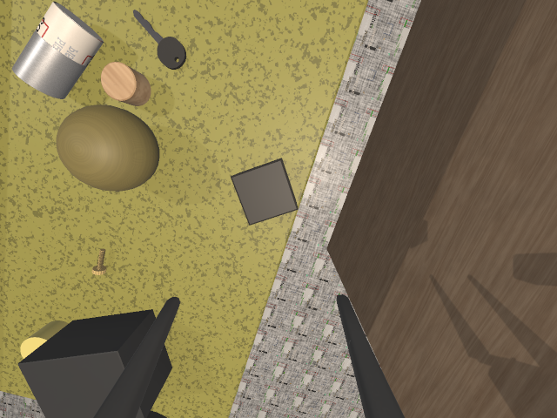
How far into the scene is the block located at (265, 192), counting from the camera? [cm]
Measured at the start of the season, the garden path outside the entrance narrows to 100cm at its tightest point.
Depth: 18.1cm.
